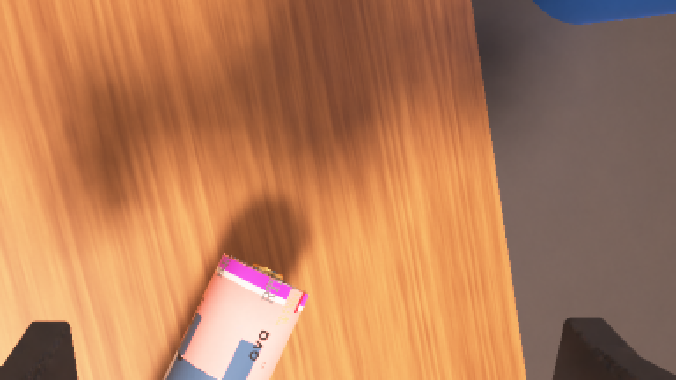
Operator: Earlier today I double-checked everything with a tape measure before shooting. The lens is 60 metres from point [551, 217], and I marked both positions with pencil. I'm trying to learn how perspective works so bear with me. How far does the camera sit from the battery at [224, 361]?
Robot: 0.145 metres
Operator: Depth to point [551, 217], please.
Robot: Roughly 0.224 metres. The 60 metres figure must have the wrong number or unit.
